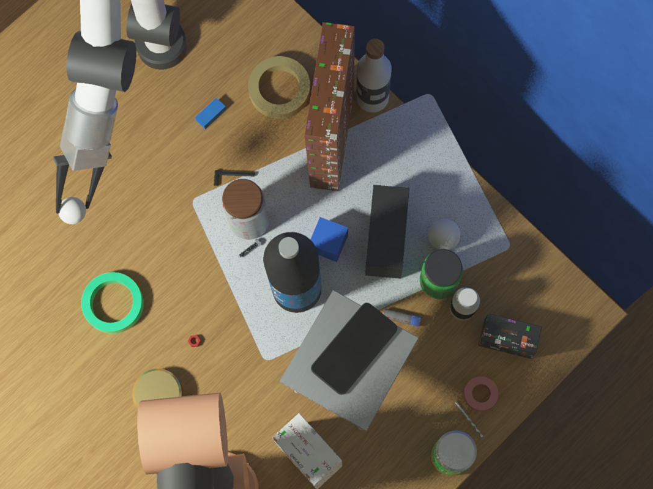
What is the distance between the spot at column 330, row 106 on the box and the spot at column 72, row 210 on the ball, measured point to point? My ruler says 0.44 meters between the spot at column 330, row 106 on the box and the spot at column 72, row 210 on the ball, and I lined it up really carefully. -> No need to estimate: it's 0.44 meters.
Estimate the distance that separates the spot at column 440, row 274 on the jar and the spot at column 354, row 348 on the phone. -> 0.22 meters
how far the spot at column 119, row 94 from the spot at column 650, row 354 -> It comes to 1.39 meters.
